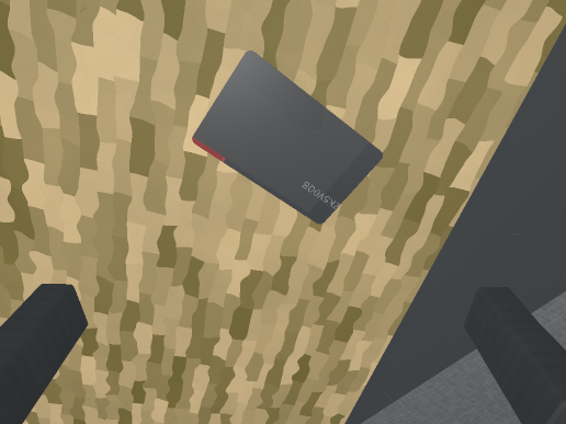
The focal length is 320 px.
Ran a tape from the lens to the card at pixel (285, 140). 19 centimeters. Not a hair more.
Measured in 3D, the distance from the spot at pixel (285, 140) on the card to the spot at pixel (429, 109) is 8.5 centimeters.
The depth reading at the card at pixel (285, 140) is 19 centimeters.
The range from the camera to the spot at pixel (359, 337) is 27.2 centimeters.
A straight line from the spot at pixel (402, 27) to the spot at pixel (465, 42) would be 3.6 centimeters long.
